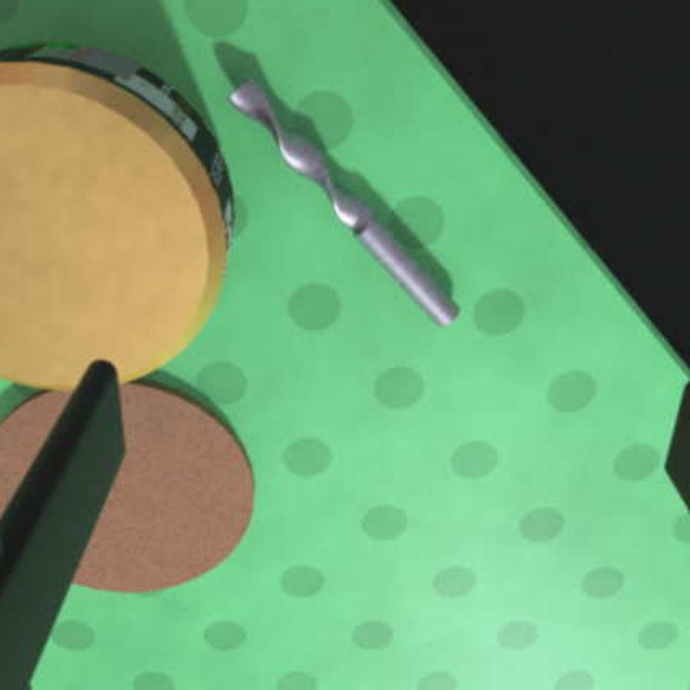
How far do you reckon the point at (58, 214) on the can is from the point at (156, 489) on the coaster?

Somewhere around 11.2 cm.

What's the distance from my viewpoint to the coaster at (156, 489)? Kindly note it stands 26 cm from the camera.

Depth: 26 cm.

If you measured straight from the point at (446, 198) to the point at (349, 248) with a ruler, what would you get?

I get 3.1 cm.

